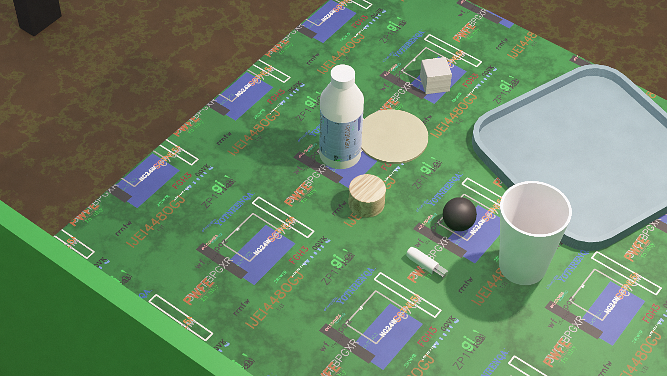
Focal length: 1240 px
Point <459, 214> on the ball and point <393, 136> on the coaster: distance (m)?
0.18 m.
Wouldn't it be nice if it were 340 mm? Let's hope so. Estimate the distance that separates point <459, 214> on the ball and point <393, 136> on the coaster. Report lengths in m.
0.18 m.
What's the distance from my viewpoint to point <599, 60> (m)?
2.97 m.
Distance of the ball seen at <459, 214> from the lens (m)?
1.53 m.
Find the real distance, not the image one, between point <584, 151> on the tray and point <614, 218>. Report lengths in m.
0.12 m.
